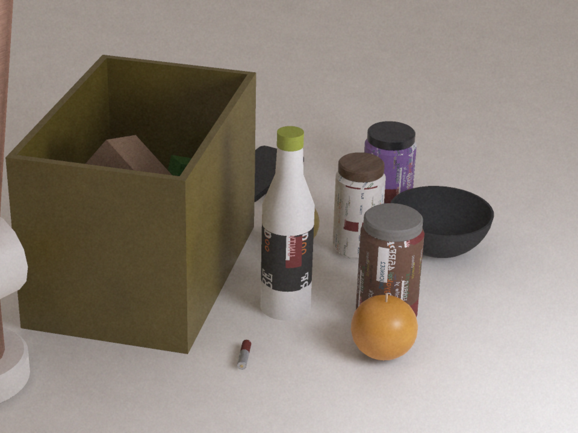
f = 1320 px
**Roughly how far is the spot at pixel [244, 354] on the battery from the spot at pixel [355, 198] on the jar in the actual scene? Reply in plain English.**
Roughly 0.27m.

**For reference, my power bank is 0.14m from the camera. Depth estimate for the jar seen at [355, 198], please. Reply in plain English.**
Depth: 1.63m.

